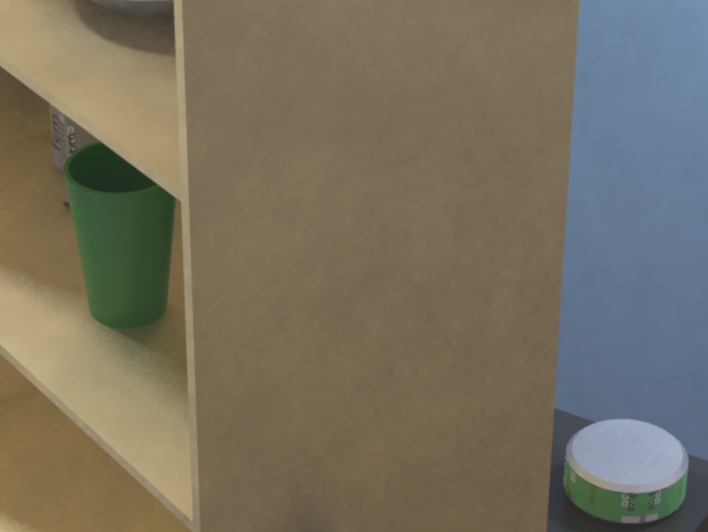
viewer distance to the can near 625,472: 1.65 m
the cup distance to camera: 1.44 m
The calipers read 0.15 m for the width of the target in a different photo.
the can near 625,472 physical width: 0.08 m
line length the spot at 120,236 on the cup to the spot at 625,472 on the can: 0.43 m
